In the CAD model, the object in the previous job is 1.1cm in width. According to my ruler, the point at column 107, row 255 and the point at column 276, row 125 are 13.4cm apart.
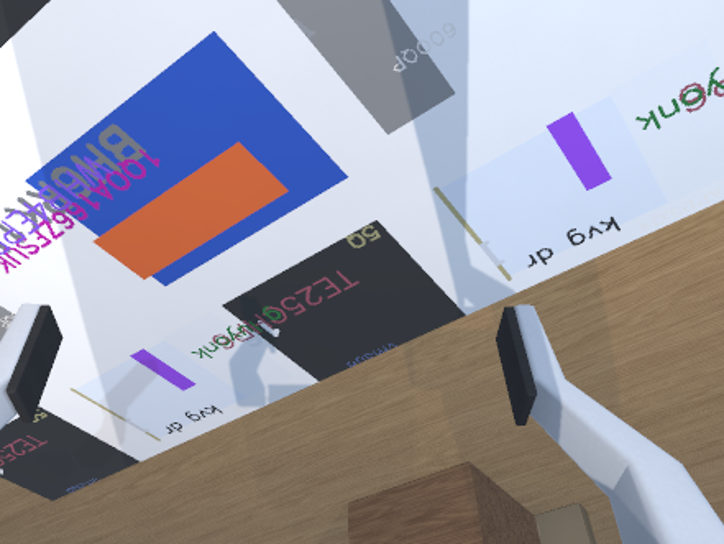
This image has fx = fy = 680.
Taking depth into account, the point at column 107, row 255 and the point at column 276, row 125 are 13.4cm apart.
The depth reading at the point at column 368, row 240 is 38.1cm.
